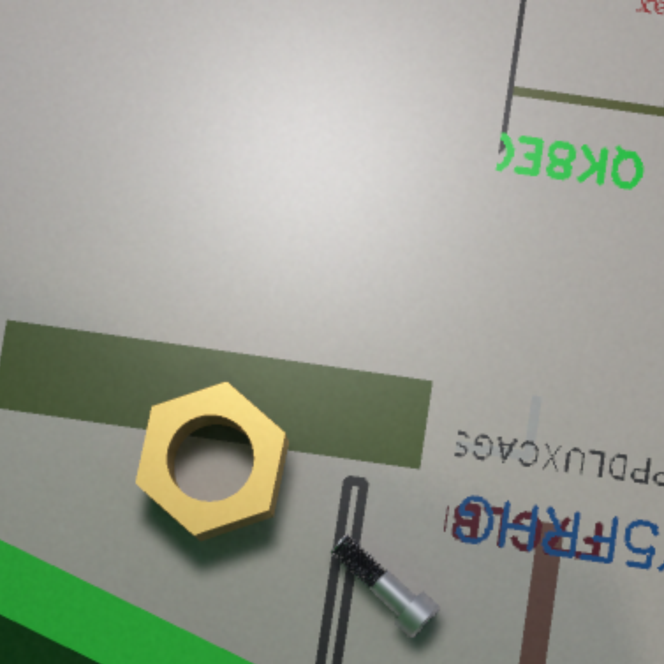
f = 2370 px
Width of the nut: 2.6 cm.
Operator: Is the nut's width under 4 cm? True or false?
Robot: True
